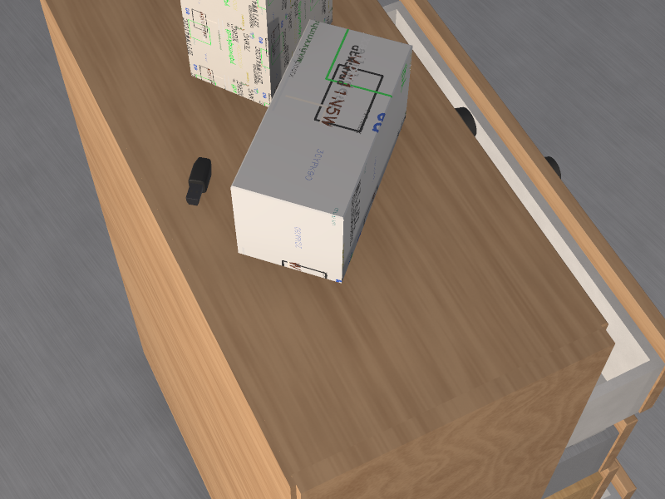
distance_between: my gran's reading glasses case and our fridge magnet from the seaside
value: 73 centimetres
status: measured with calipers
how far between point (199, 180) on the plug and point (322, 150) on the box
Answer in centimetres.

10 centimetres

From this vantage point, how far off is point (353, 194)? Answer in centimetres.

64 centimetres

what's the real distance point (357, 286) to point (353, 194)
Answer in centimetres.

7.4 centimetres

